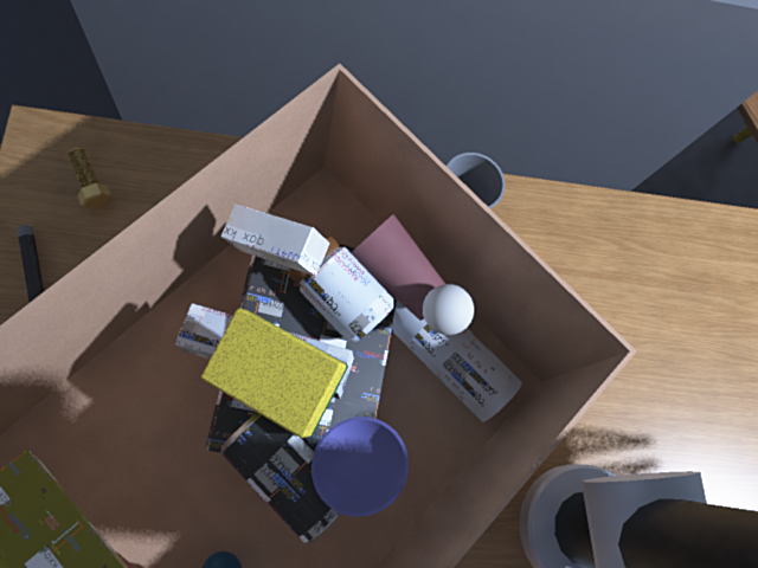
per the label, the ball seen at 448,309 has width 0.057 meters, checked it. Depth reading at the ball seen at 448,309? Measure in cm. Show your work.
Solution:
True span ≈ 5.7 cm (as stated)
Edge pixels: (423, 309), (473, 309)
Span in the image = 473 − 423 = 50 px
Focal length ≈ 650 px
Distance from the camera = focal length × true span / span in the image = 650 × 5.7 / 50 = 74.1 cm
